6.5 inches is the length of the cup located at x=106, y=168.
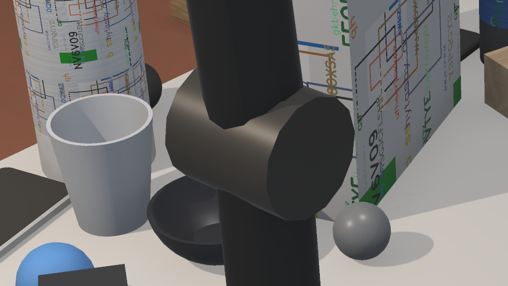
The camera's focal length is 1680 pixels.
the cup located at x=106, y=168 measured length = 6.5 inches.
